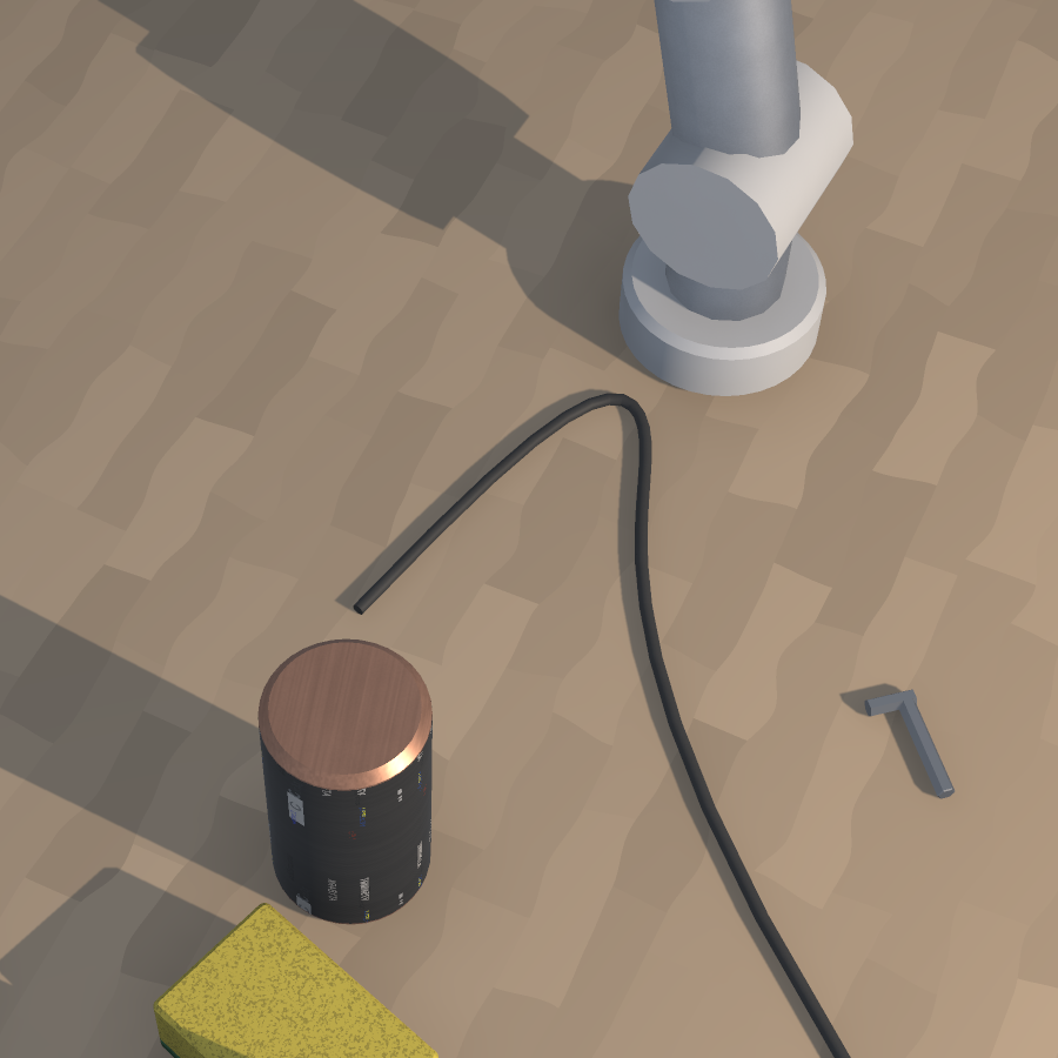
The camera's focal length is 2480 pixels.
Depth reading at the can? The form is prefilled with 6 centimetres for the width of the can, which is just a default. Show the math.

Real size ≈ 6.4 cm
Edges: (265, 782), (430, 782)
Apparent size = 430 − 265 = 165 px
Distance from the camera = focal length × real size ÷ apparent size = 2480 × 6.4 ÷ 165 = 96.2 cm
